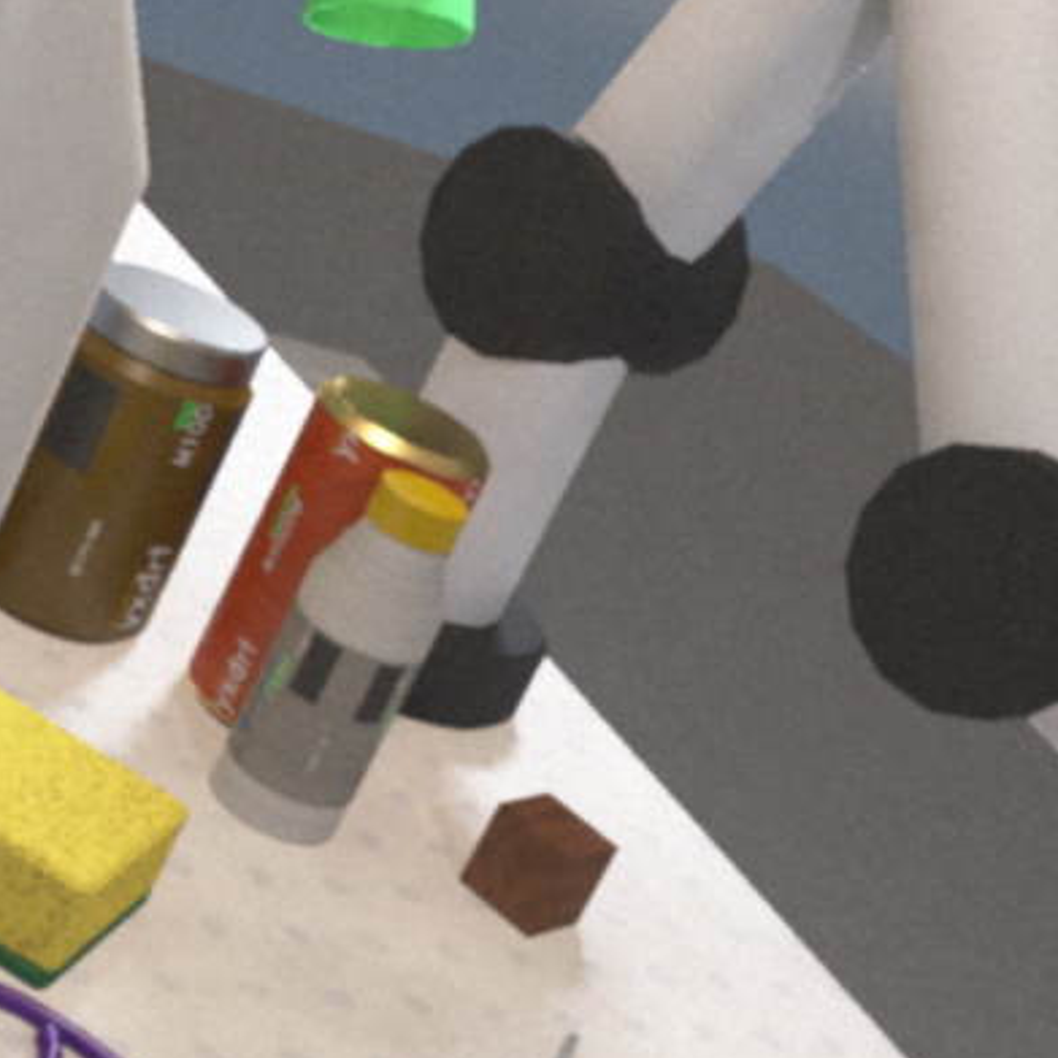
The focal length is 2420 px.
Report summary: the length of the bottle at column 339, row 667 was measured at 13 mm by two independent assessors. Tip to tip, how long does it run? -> It looks closer to 12.6 cm, so I'd double-check that 13 mm.
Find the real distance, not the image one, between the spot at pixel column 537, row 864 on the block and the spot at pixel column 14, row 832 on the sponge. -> Approx. 21.6 cm.
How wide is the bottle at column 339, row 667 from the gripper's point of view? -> Approx. 4.5 cm.
